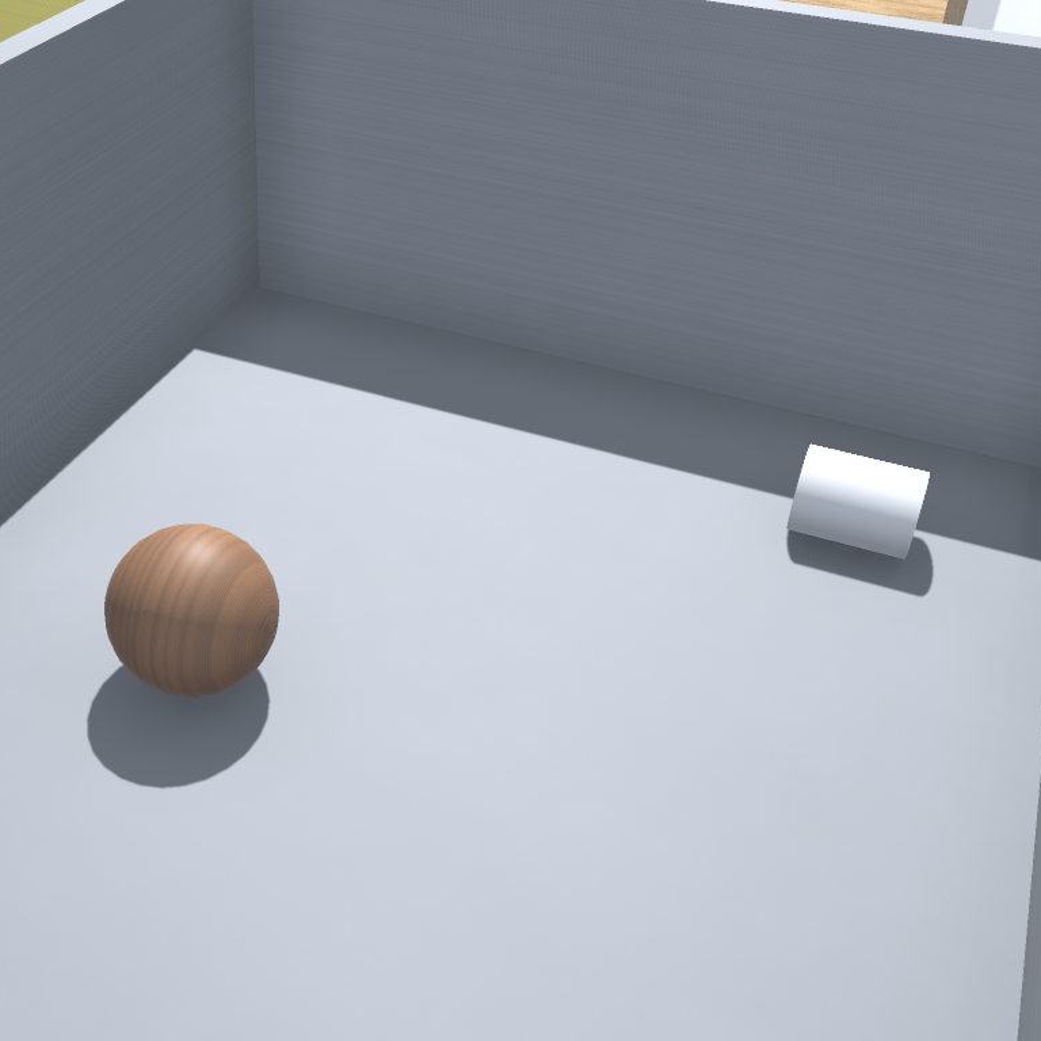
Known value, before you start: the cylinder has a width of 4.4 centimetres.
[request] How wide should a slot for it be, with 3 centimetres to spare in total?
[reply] 7.4 centimetres.
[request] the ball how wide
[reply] 5.5 centimetres.
